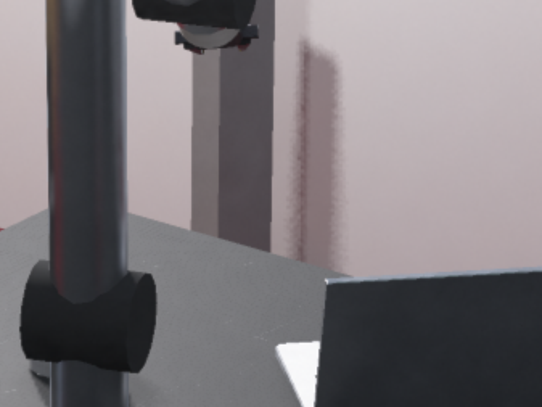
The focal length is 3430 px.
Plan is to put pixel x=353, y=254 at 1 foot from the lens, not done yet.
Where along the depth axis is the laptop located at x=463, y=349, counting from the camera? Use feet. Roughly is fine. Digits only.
11
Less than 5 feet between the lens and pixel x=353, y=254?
nope
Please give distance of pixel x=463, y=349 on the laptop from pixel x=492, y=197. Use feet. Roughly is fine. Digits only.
8
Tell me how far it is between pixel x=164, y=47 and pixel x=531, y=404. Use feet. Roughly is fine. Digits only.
8
